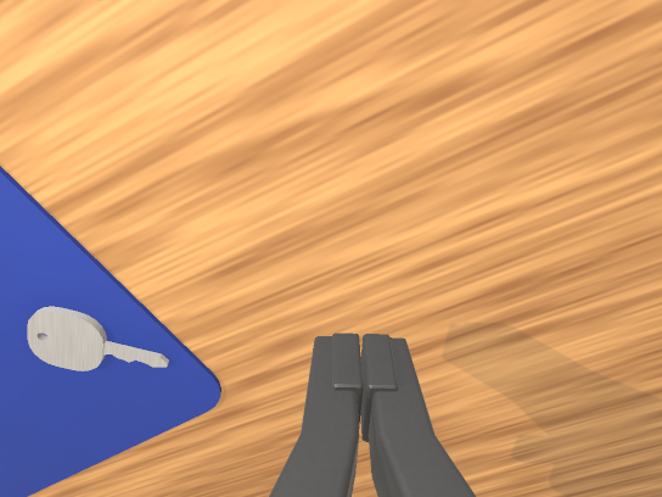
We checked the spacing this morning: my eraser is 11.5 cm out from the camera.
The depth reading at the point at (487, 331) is 16.7 cm.
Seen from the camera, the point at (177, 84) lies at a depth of 12.7 cm.
